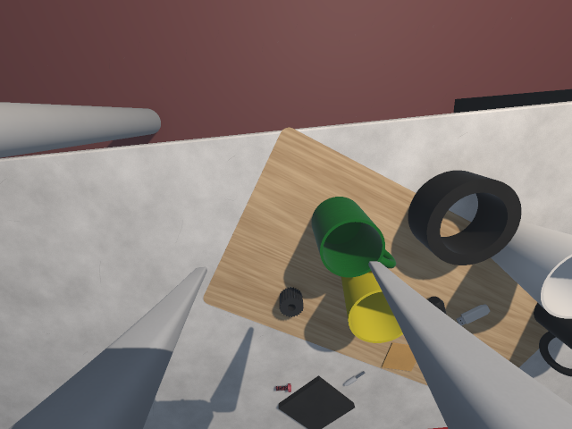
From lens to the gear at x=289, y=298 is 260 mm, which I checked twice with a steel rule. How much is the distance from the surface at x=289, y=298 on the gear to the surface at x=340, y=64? 635 mm
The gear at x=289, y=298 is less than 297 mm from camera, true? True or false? true
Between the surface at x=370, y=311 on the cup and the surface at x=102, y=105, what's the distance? 804 mm
